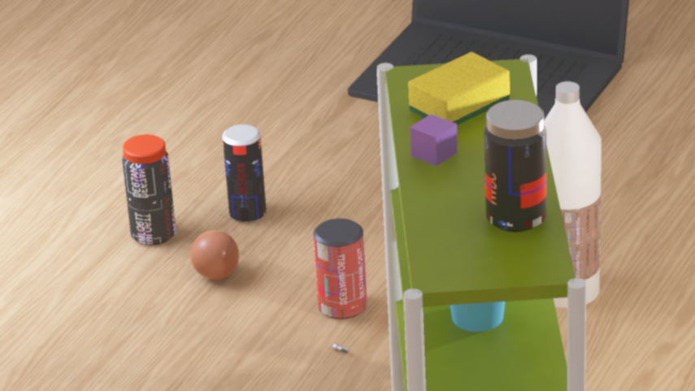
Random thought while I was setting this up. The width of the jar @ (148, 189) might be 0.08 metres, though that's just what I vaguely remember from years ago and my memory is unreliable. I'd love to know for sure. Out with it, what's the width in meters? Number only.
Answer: 0.06
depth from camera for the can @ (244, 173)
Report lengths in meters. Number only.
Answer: 3.54
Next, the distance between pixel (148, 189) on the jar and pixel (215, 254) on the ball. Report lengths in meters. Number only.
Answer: 0.15
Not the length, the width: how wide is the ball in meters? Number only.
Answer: 0.07
